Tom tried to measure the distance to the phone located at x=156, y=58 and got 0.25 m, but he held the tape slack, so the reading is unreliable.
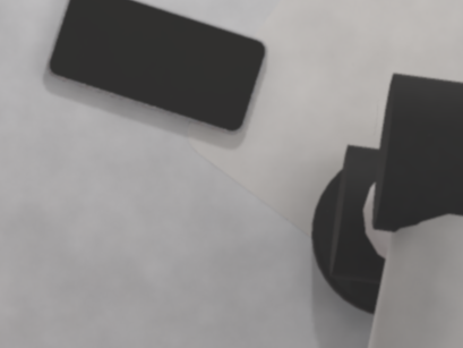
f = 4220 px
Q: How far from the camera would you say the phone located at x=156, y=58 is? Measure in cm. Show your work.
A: Physical span ≈ 7.7 cm
Edges: (141, 106), (172, 10)
Span in pixels = √((172 − 141)² + (106 − 10)²) = 101 px
Distance = focal length × physical span ÷ span in pixels = 4220 × 7.7 ÷ 101 = 321.7 cm
